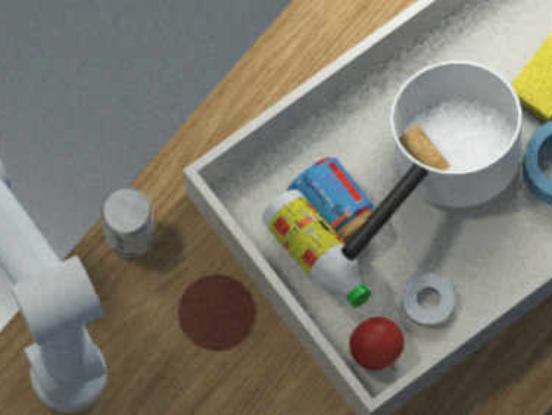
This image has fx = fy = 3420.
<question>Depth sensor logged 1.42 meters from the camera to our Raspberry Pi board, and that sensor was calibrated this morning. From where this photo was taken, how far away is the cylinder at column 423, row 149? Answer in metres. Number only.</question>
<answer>4.49</answer>
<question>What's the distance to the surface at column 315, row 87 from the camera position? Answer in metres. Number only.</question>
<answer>4.47</answer>
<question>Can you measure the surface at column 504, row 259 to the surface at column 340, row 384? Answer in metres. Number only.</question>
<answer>0.29</answer>
